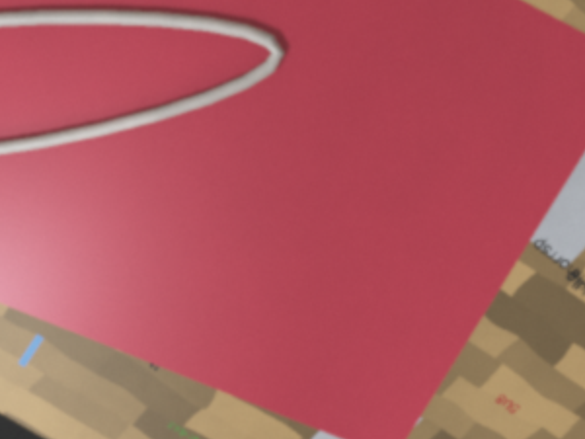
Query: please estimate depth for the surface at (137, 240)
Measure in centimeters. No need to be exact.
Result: 33 cm
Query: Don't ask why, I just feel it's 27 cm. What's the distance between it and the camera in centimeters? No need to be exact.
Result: 33 cm
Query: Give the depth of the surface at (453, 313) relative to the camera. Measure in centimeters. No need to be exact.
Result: 34 cm
